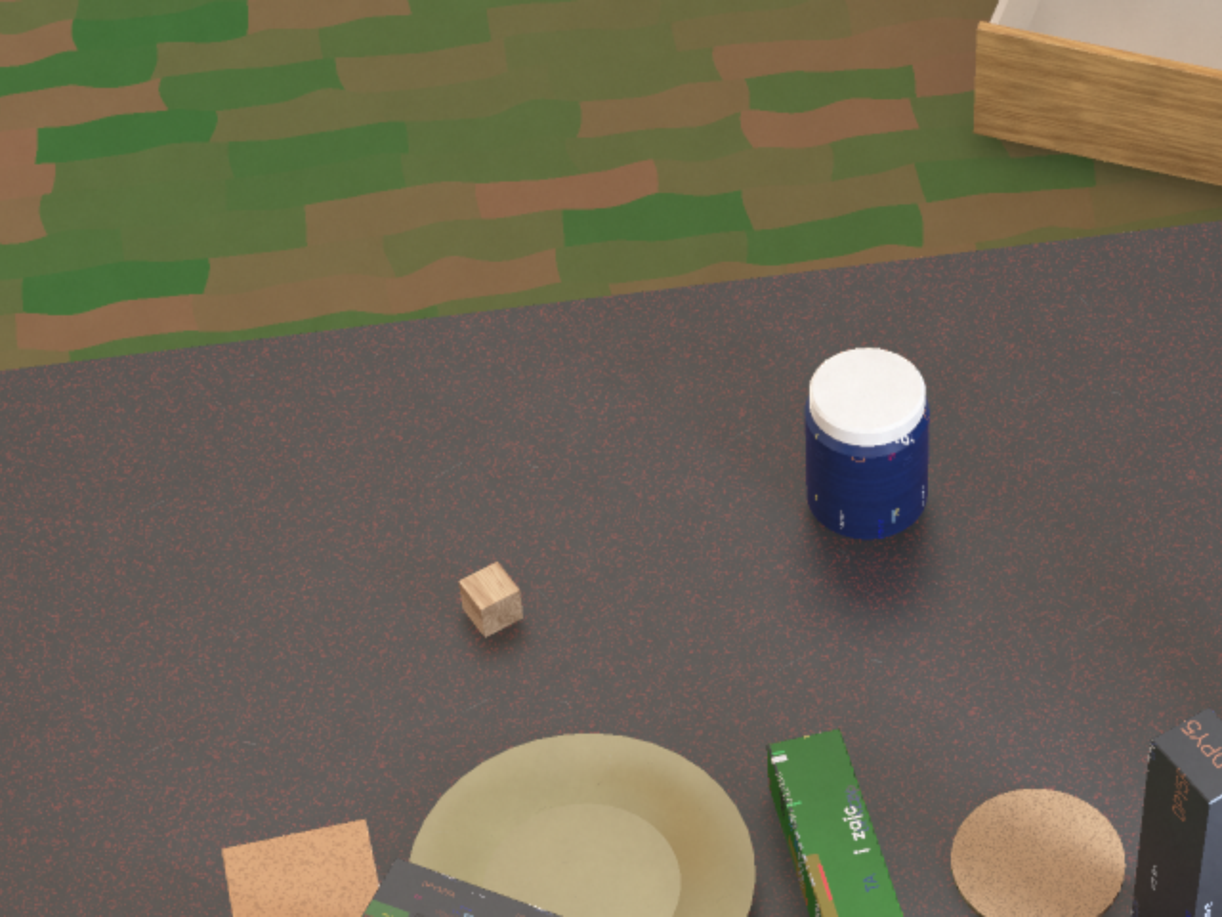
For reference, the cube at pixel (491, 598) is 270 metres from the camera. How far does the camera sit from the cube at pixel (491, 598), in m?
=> It looks closer to 1.98 metres, so I'd double-check that 270 metres.
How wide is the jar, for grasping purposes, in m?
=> 0.07 metres
